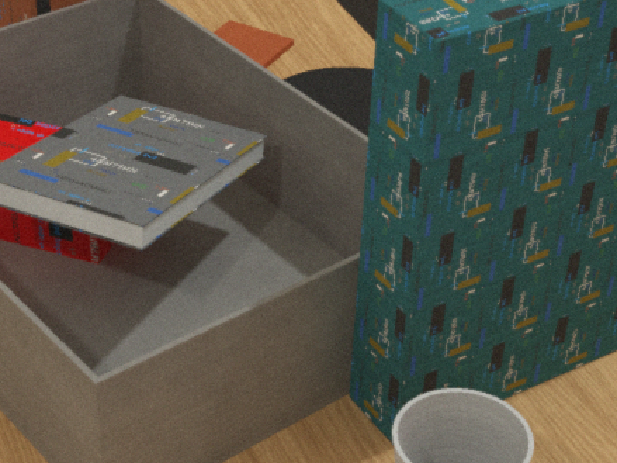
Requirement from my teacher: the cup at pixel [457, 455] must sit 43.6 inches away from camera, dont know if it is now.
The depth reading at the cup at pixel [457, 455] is 35.4 inches.
